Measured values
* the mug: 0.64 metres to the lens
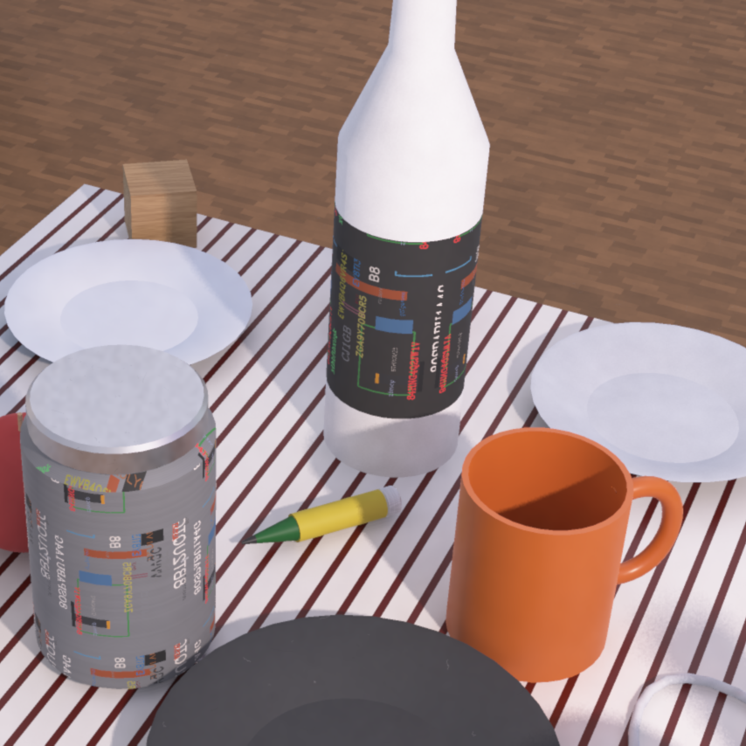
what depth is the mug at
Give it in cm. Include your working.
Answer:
Depth ≈ 64.0 cm (given)
Answer: 64.0 cm
